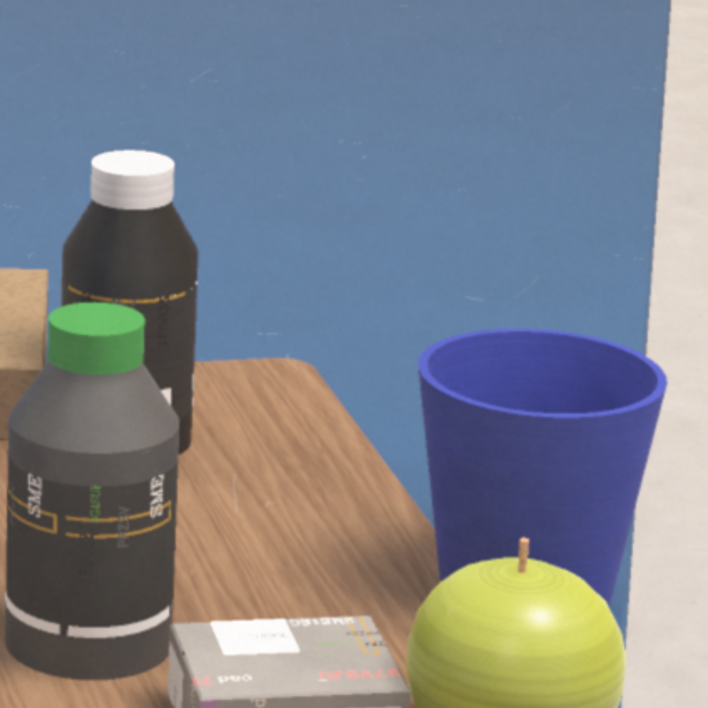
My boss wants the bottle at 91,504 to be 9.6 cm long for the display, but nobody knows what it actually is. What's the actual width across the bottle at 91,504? That'd be about 5.3 cm.
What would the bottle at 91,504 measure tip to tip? close to 11.9 cm
